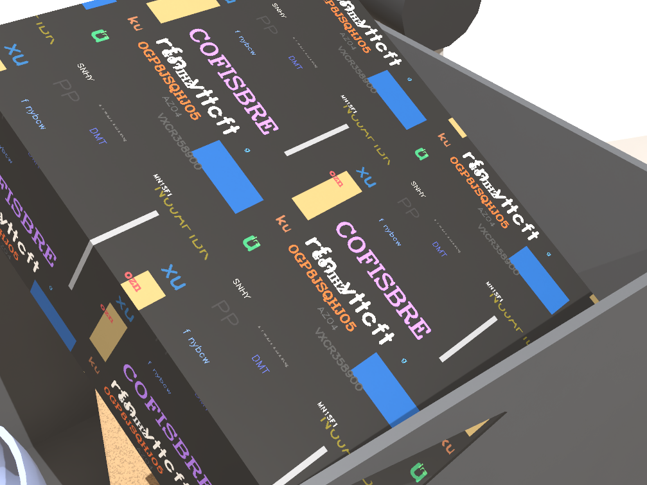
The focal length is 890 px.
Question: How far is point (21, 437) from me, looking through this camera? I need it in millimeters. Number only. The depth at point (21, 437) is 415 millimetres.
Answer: 415

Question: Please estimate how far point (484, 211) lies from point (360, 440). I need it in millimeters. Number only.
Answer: 88

